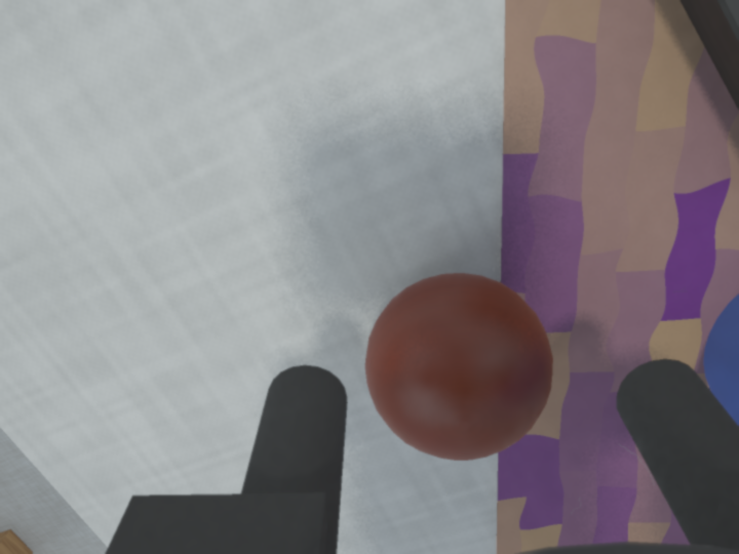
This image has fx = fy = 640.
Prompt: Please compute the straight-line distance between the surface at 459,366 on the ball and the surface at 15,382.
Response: about 13.7 cm

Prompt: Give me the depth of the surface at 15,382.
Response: about 18.7 cm

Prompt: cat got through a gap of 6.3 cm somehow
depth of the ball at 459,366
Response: about 12.6 cm

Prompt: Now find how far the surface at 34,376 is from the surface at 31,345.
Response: about 1.1 cm

